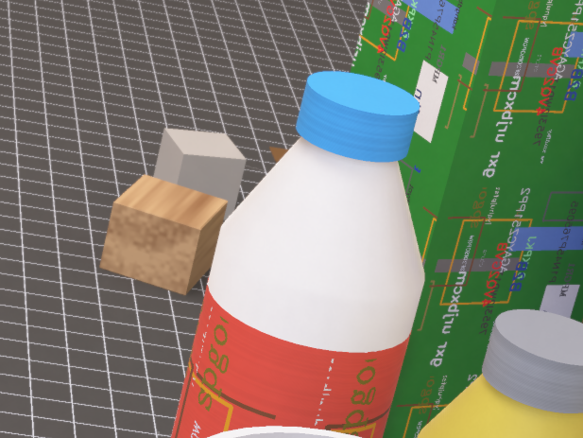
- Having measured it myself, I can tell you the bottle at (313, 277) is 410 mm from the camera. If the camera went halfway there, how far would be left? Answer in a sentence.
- That would be 205 mm.
